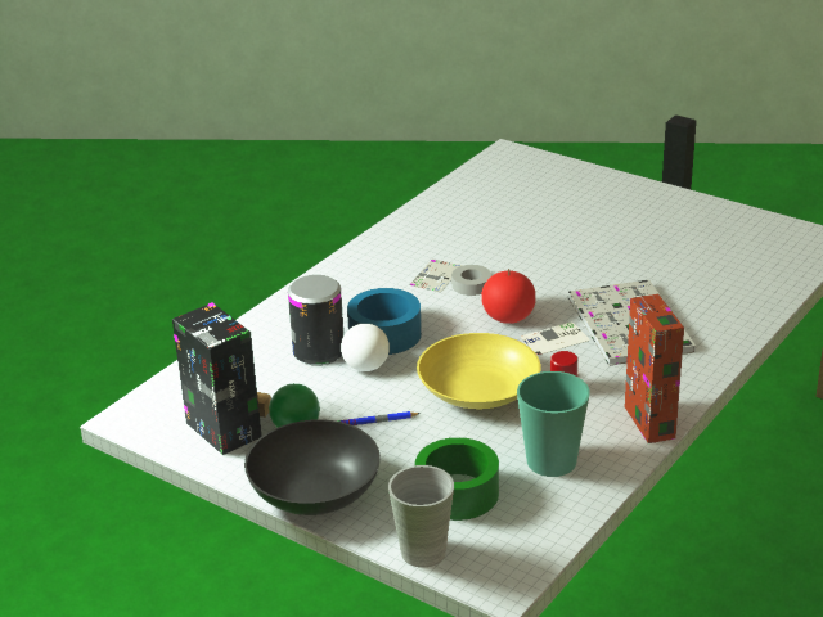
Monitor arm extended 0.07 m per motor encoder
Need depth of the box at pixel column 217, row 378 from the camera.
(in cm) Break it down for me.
Actual size ≈ 19.1 cm
Edges: (208, 305), (228, 451)
Size in the image = √((228 - 208)² + (451 - 305)²) = 147 px
Focal length ≈ 1500 px
Distance = focal length × actual size / size in the image = 1500 × 19.1 / 147 = 194.9 cm
